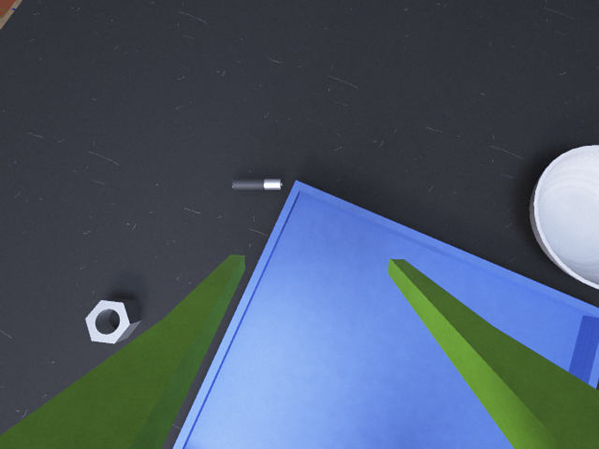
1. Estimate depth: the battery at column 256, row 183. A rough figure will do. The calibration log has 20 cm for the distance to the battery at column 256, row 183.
The depth is 20 cm.
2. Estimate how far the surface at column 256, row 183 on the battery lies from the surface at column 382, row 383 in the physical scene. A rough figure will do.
Straight line: 17 cm.
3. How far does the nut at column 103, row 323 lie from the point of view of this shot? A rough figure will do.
19 cm from the camera.
